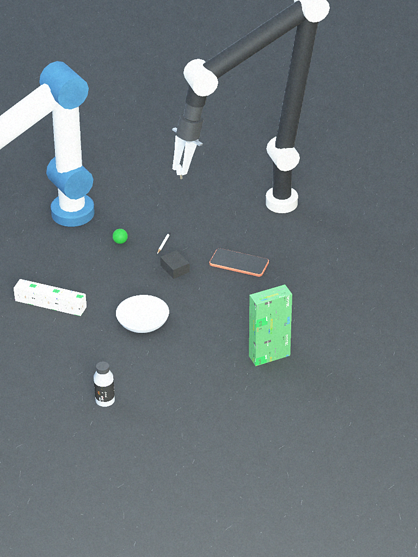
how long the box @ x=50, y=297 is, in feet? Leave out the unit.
0.6

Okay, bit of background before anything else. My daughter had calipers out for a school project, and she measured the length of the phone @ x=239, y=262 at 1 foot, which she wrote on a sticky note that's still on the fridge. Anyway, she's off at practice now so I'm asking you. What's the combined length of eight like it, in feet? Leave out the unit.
8

